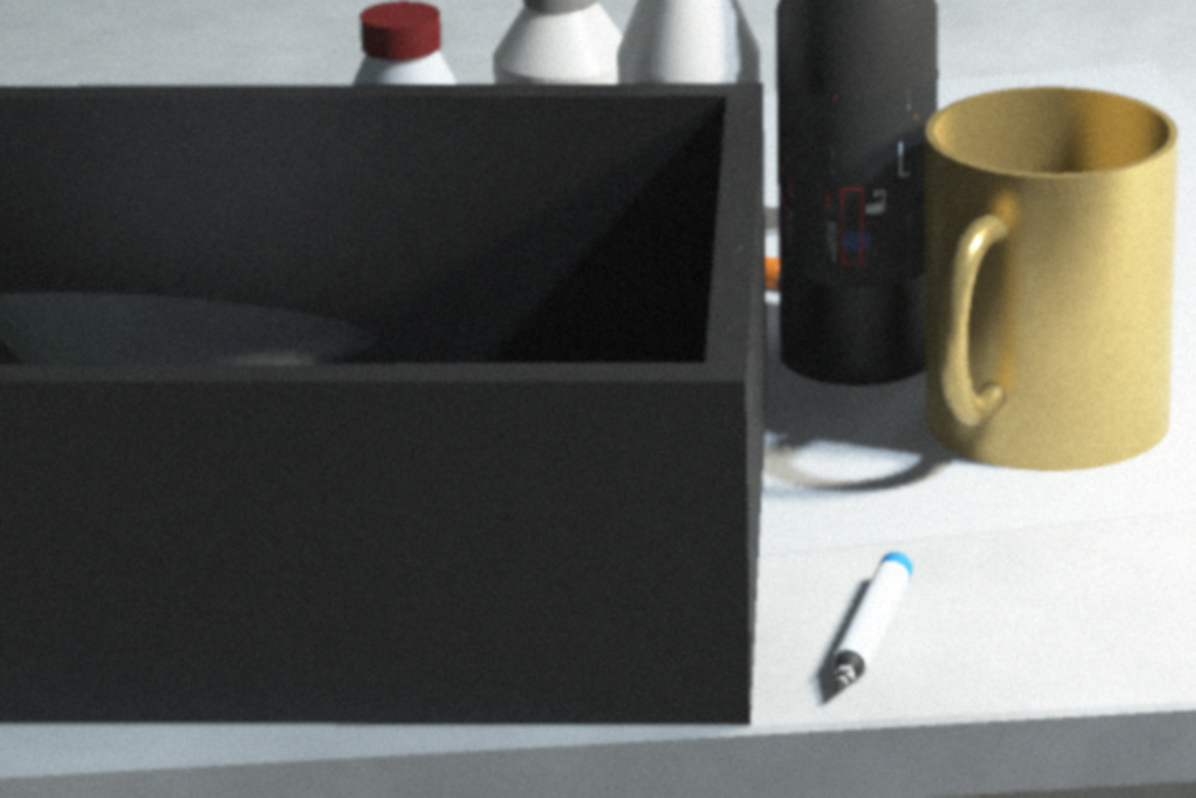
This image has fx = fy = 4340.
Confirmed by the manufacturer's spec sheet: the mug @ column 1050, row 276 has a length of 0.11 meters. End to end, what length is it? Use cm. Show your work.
Actual size = 11.0 cm (as stated)
No estimate is needed, so the answer is 11.0 cm.
